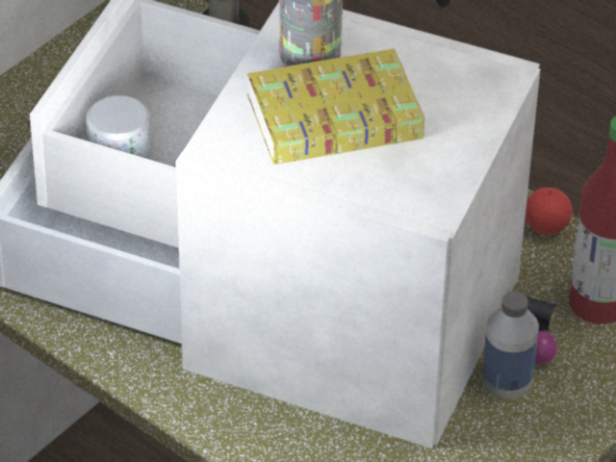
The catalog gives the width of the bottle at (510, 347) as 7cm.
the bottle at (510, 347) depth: 367cm
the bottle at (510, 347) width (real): 7cm
